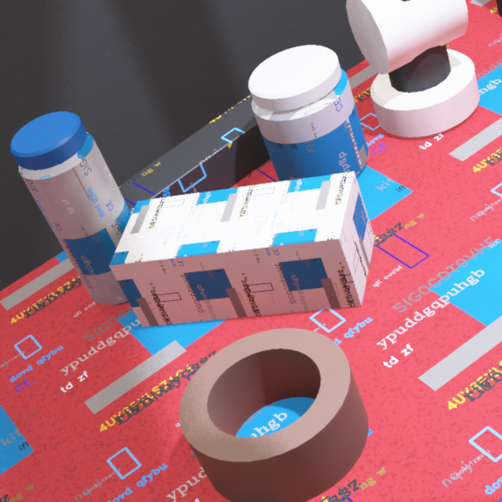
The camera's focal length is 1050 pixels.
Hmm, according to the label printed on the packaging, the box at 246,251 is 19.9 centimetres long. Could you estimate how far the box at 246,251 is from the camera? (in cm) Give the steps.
True size = 19.9 cm (as stated)
Edges: (113, 272), (373, 236)
Apparent size = √((373 − 113)² + (272 − 236)²) = 262 px
Distance from the camera = focal length × true size ÷ apparent size = 1050 × 19.9 ÷ 262 = 79.8 cm
